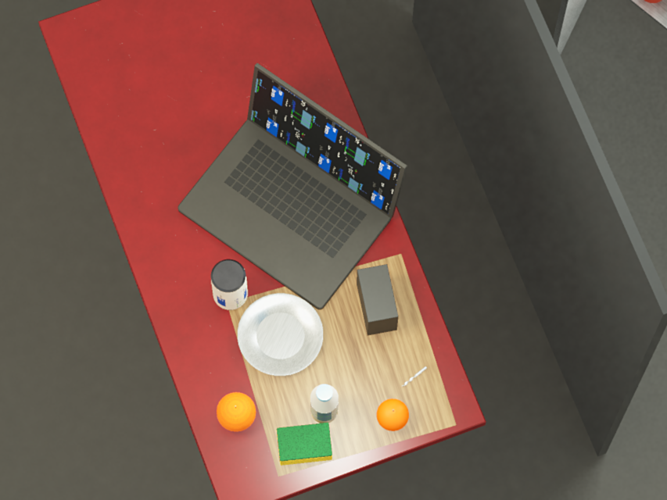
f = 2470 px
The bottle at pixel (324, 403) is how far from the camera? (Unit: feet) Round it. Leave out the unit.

15

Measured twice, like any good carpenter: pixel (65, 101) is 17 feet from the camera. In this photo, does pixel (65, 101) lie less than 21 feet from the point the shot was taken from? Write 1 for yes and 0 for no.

1

